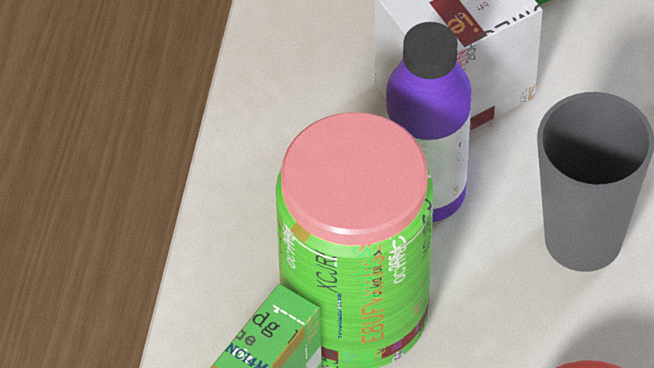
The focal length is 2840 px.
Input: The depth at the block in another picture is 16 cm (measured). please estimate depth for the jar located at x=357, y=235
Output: Approximately 150 cm.
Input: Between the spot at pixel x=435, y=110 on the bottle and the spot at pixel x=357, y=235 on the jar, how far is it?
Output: Approximately 12 cm.
